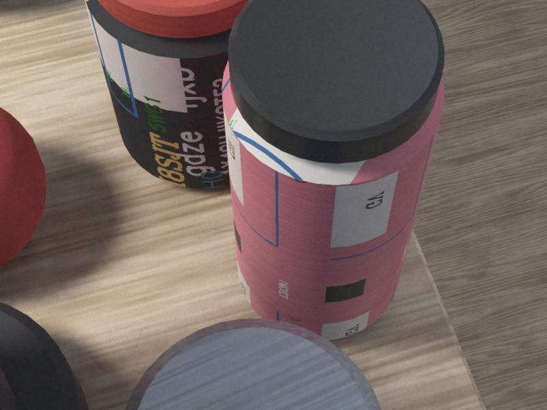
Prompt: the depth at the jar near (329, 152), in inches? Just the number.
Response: 10.2

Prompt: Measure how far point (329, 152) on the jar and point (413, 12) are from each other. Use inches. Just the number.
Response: 1.8

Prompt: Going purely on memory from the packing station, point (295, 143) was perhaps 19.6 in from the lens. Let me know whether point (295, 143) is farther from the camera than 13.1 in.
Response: No

